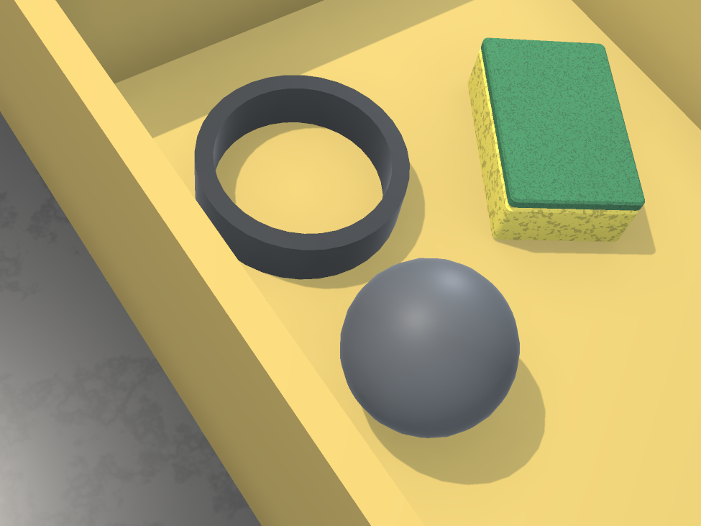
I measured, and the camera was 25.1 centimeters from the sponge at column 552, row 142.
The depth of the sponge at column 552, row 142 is 25.1 centimeters.
